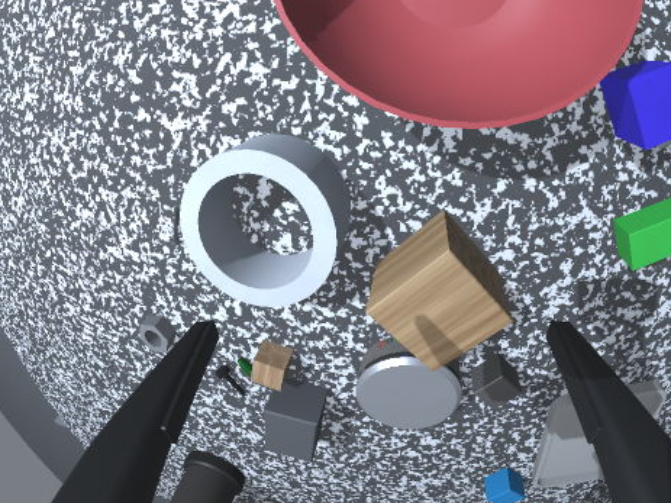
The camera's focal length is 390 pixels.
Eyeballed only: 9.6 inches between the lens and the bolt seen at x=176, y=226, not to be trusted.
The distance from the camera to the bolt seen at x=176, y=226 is 11.6 inches.
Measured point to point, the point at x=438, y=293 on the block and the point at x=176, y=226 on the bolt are 8.2 inches apart.
